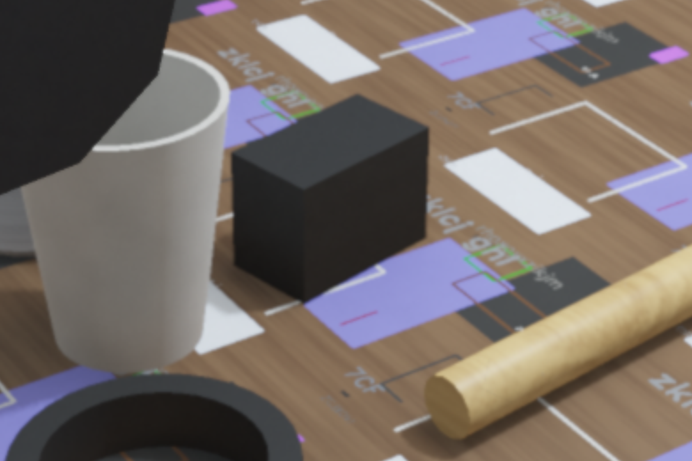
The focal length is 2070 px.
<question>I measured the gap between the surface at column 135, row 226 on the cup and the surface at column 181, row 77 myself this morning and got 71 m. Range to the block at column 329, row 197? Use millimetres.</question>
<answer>806 millimeters</answer>
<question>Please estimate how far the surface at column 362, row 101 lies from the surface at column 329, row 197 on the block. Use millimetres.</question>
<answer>64 millimeters</answer>
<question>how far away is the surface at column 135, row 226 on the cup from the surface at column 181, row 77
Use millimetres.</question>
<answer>Roughly 71 millimeters. The 71 m figure must have the wrong number or unit.</answer>
